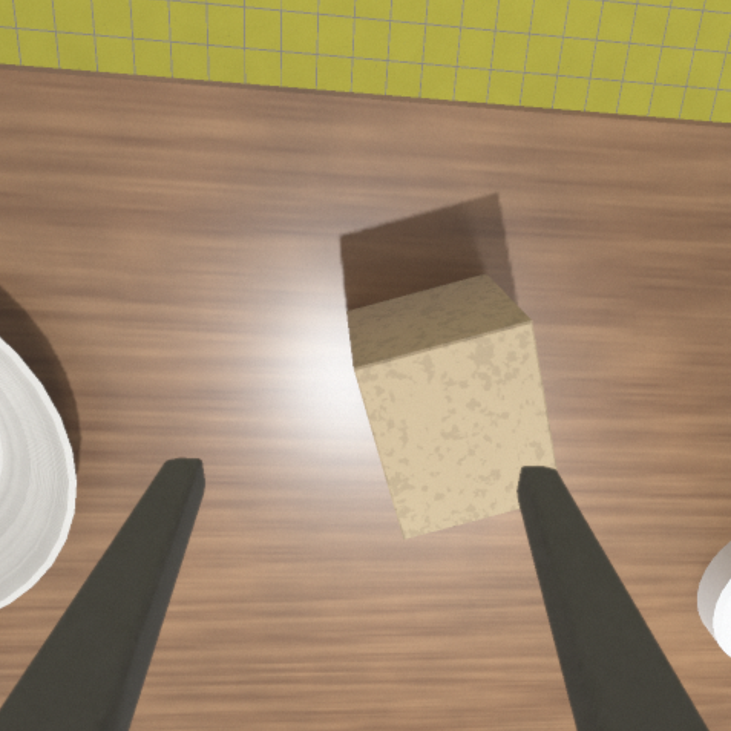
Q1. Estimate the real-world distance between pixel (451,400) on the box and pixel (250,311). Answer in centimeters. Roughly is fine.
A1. Approximately 10 centimeters.

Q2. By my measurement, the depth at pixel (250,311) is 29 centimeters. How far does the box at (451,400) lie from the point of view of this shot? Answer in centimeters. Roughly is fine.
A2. 23 centimeters from the camera.

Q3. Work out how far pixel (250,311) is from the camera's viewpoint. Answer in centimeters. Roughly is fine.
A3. The camera is 29 centimeters from pixel (250,311).

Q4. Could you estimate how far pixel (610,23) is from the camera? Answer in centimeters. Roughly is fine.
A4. The camera is 89 centimeters from pixel (610,23).

